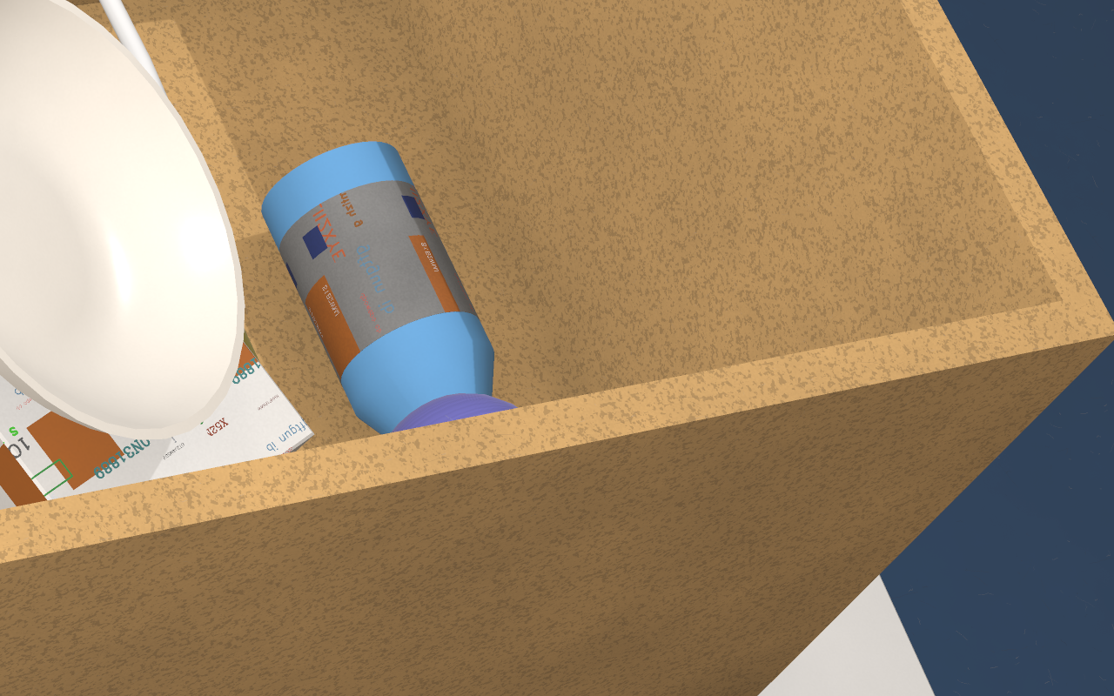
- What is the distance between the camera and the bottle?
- 4.4 feet
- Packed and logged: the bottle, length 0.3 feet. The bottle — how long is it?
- 0.3 feet
